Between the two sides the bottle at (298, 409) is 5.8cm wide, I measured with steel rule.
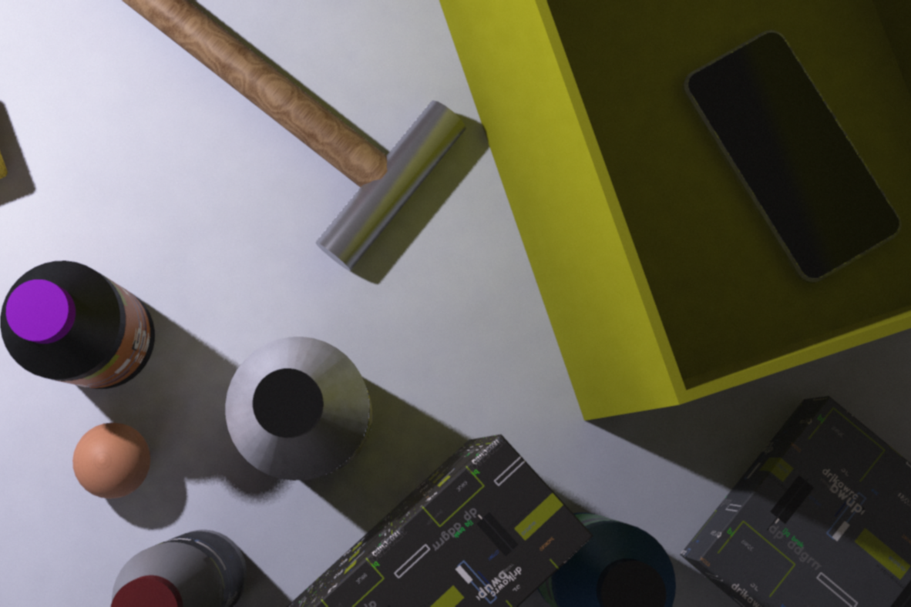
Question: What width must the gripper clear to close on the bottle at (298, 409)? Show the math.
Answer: True size ≈ 5.8 cm, as given
So the width is 5.8 cm.
